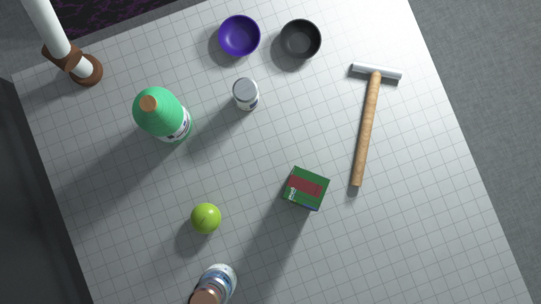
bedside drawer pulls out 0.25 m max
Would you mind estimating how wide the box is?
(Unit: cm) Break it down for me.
Depth ≈ 128.2 cm
Opposite edges: (287, 181), (323, 196)
Span in the image = √((323 − 287)² + (196 − 181)²) = 39 px
Focal length ≈ 680 px
Physical span = depth × span in the image / focal length = 128.2 × 39 / 680 = 7.4 cm
